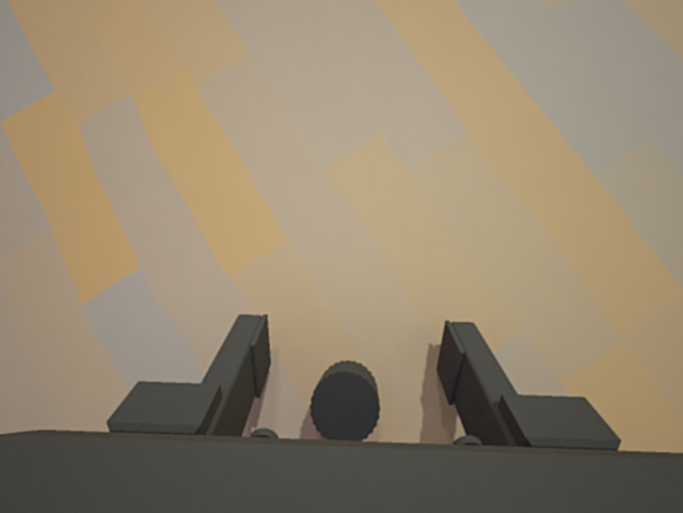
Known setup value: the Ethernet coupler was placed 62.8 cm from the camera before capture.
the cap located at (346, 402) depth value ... 9.6 cm.
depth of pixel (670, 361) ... 10.9 cm.
